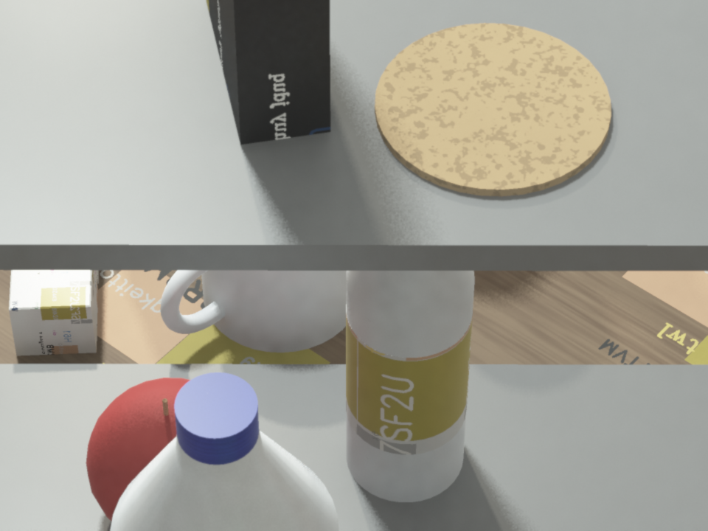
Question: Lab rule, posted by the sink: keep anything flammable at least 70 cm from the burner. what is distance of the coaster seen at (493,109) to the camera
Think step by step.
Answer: Real size: about 9.7 cm
Edge pixels: (375, 109), (610, 109)
Size in pixels = 610 - 375 = 235 px
Focal length: about 2330 px
Distance from the camera = focal length * real size / size in pixels = 2330 * 9.7 / 235 = 96.2 cm
